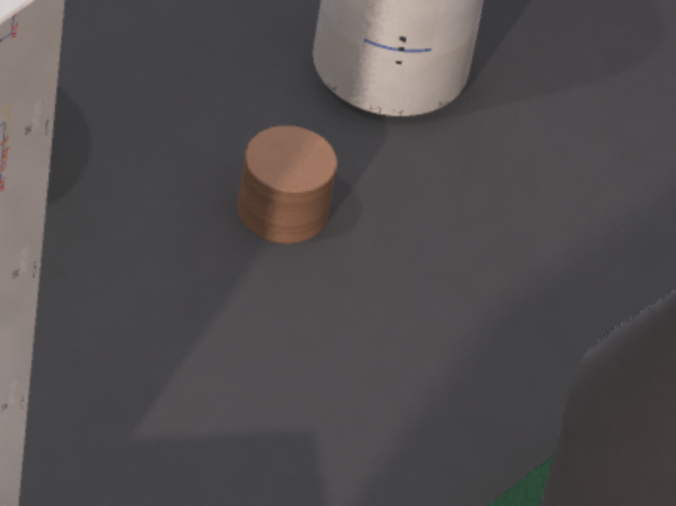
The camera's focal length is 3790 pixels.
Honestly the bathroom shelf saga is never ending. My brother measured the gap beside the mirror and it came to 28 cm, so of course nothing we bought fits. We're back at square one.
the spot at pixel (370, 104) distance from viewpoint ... 150 cm
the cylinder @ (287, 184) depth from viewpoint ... 143 cm
